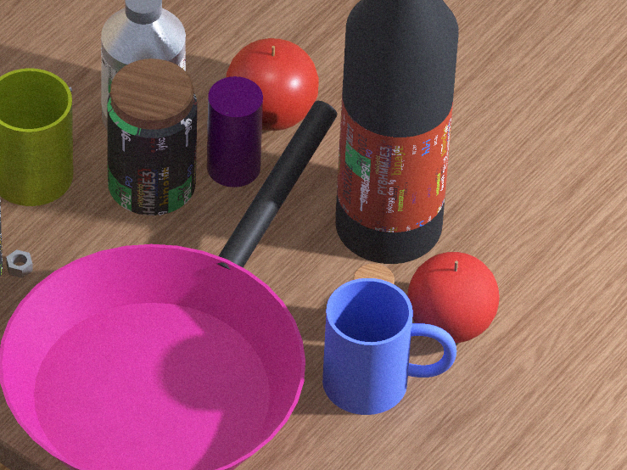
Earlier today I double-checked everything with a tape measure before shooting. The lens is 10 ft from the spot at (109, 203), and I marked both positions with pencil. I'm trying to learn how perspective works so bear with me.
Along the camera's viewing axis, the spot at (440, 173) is 9.8 ft out.
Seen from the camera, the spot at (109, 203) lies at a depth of 10 ft.
